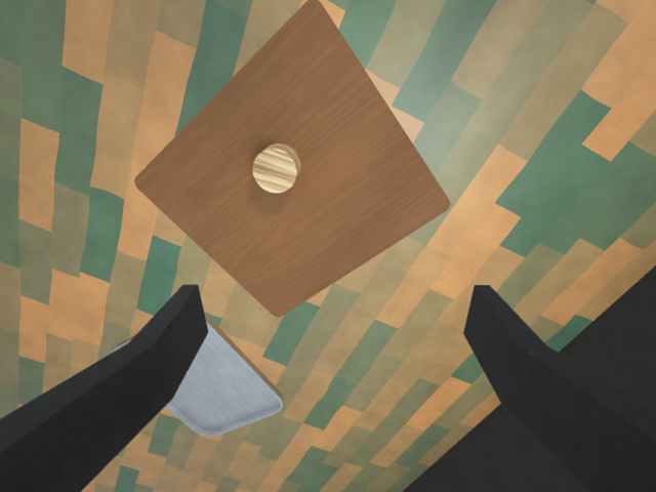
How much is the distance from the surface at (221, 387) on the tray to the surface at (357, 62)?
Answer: 578 millimeters
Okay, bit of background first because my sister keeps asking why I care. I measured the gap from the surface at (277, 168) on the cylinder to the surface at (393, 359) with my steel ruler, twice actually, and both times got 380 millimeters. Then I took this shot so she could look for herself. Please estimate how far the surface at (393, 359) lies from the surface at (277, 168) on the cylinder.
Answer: 380 millimeters
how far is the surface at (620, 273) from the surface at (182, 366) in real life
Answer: 583 millimeters
